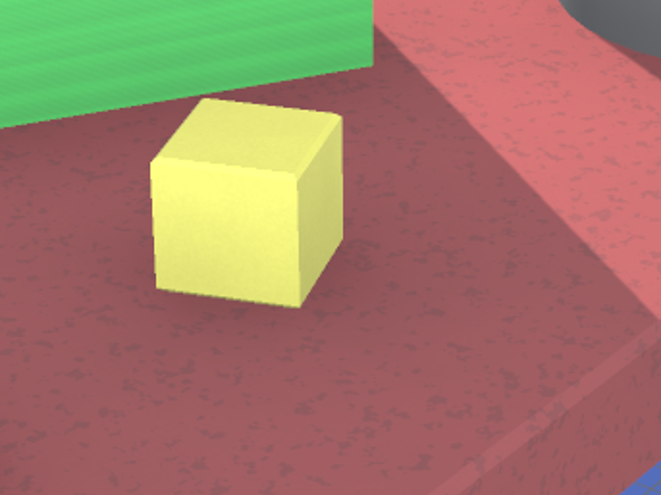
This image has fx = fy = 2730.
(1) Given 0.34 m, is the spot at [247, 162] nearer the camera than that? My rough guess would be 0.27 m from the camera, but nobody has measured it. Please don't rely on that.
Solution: No.
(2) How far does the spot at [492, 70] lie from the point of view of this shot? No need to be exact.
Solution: 0.56 m.
